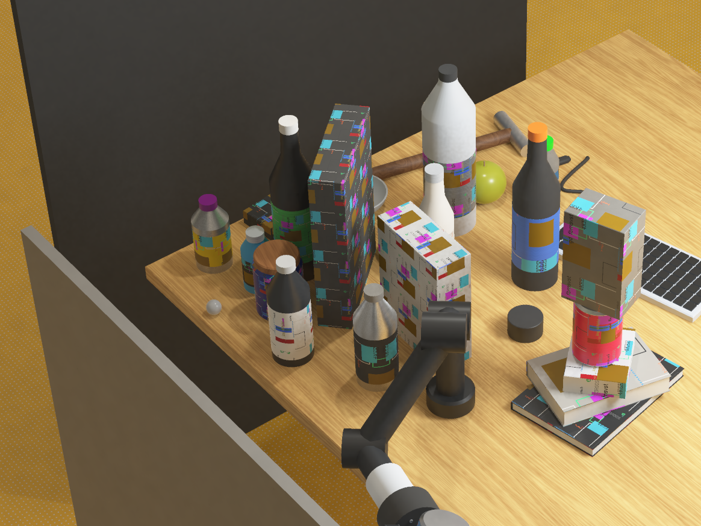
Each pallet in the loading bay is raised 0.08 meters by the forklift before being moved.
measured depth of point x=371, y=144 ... 4.1 meters.
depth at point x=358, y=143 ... 3.1 meters.
